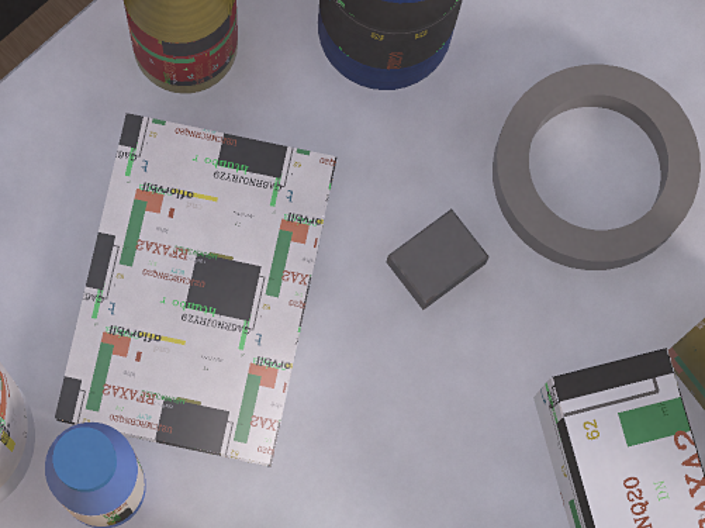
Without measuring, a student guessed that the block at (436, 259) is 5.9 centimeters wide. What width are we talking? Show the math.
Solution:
Distance ≈ 115.7 cm
Endpoints: (404, 284), (470, 234)
Size in pixels = √((470 - 404)² + (284 - 234)²) = 83 px
Focal length ≈ 2140 px
Physical size = distance × size in pixels / focal length = 115.7 × 83 / 2140 = 4.5 cm
